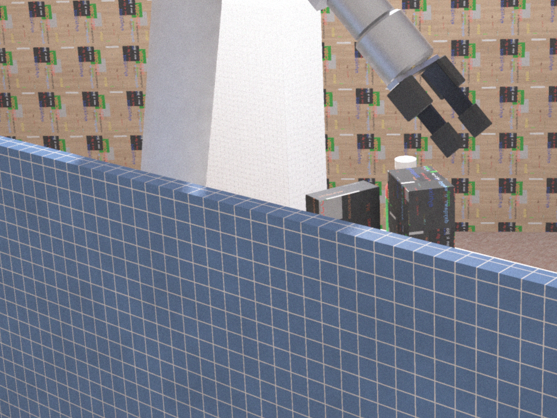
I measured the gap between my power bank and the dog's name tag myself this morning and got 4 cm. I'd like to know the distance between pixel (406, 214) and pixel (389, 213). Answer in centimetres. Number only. 8
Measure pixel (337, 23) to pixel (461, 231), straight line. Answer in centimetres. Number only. 80
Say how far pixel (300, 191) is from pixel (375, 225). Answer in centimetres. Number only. 118
